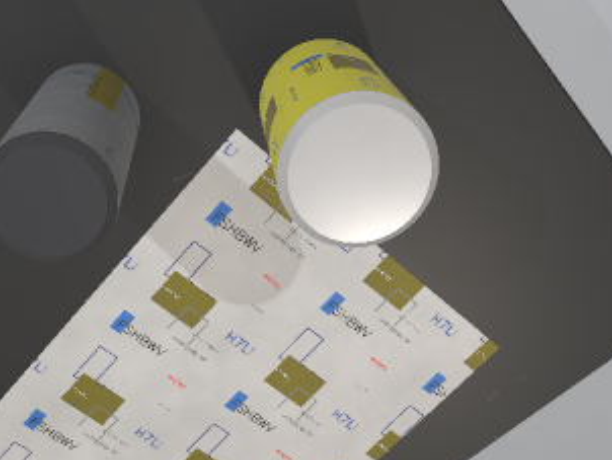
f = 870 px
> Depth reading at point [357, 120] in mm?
around 342 millimeters
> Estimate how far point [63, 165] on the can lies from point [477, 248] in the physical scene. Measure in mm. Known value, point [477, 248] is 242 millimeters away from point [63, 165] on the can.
242 millimeters
